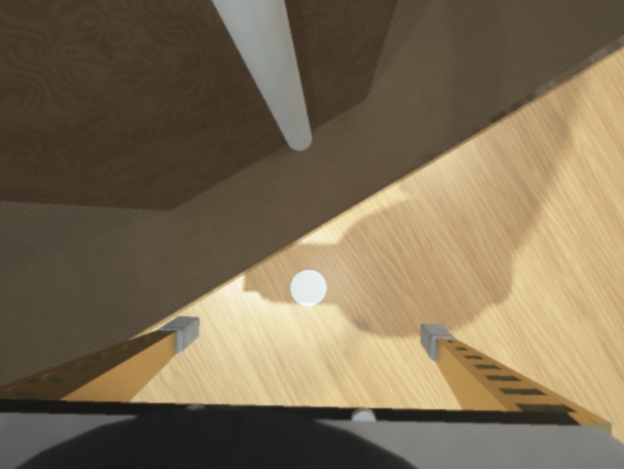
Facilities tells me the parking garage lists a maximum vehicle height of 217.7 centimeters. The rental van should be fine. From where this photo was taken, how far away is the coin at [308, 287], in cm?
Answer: 19.2
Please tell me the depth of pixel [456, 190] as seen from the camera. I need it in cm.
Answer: 18.3
